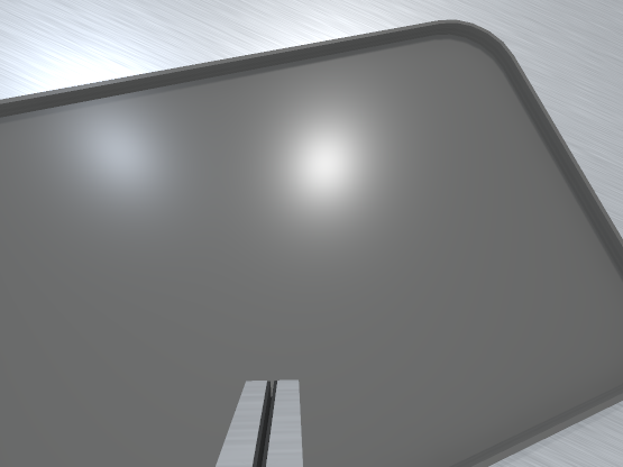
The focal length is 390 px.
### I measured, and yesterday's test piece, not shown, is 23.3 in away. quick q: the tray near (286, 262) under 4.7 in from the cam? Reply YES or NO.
NO

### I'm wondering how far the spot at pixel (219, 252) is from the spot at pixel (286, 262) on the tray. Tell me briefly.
My estimate is 1.2 in.

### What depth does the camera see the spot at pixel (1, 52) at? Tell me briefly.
Roughly 7.4 in from the viewpoint.

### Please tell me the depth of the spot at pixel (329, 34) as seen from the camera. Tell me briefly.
Its depth is about 8.5 in.

